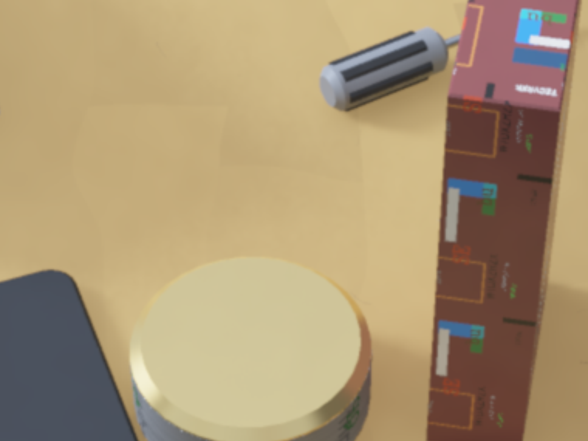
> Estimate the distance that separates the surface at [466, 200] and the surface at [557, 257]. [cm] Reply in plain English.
16.4 centimetres or so.
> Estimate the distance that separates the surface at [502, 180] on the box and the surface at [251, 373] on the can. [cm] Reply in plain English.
Just about 13.2 centimetres.
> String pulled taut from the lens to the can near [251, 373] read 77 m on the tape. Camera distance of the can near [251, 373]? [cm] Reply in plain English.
That 77 m doesn't fit this picture. I'd estimate 76.7 centimetres.
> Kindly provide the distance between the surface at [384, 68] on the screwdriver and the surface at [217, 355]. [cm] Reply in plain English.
It comes to 17.5 centimetres.
